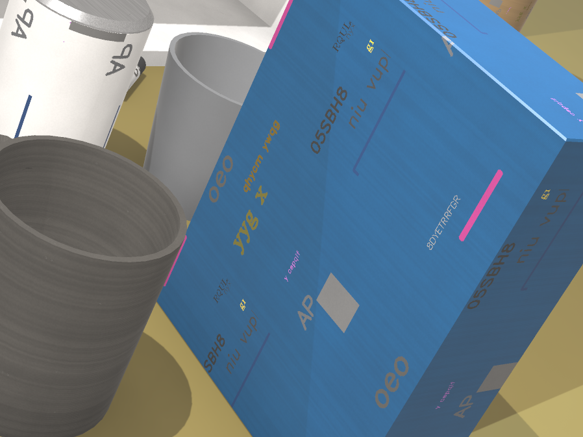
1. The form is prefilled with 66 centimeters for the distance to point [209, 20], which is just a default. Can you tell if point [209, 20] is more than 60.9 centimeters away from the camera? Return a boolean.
true
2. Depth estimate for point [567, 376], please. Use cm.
70.3
